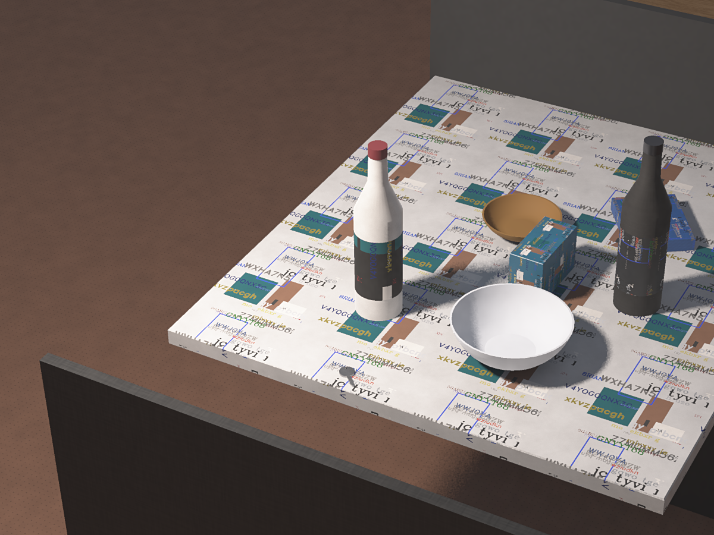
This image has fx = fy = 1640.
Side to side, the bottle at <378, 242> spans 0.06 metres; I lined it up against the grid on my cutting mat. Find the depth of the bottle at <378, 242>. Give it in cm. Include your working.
Real span = 6.0 cm (as stated)
Edges: (353, 230), (402, 230)
Apparent span = 402 − 353 = 49 px
Depth = focal length × real span ÷ apparent span = 1640 × 6.0 ÷ 49 = 200.8 cm
